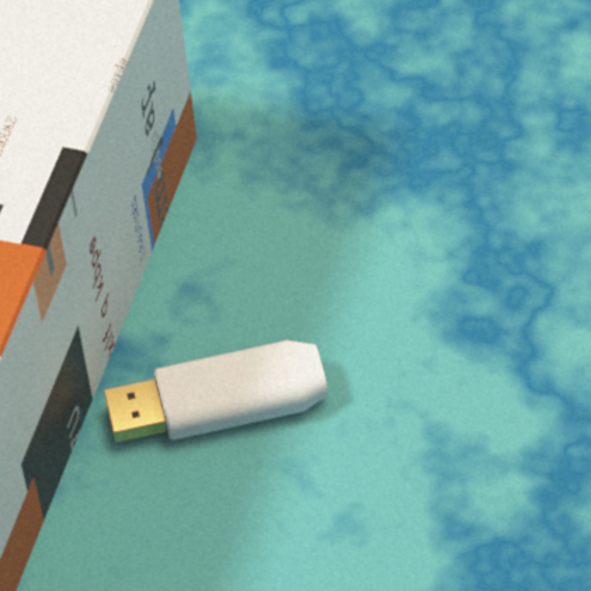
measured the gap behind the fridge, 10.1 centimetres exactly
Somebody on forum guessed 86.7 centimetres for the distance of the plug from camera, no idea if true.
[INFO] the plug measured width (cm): 1.7
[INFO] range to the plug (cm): 68.6
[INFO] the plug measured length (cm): 4.9
